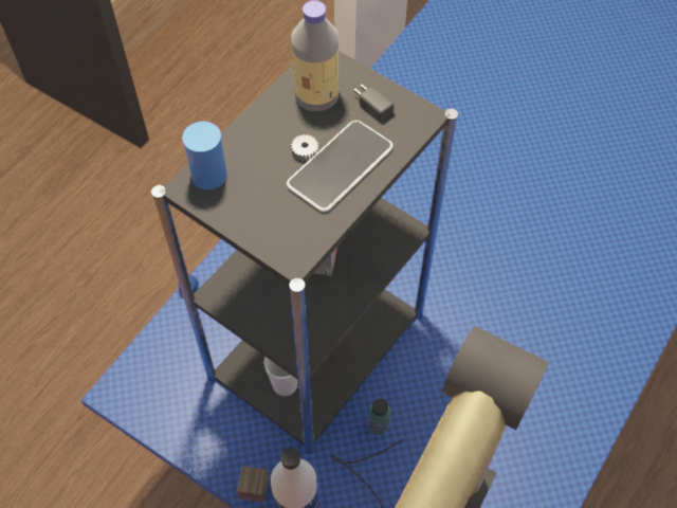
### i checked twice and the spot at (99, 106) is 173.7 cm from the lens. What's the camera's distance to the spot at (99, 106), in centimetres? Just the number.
173.7

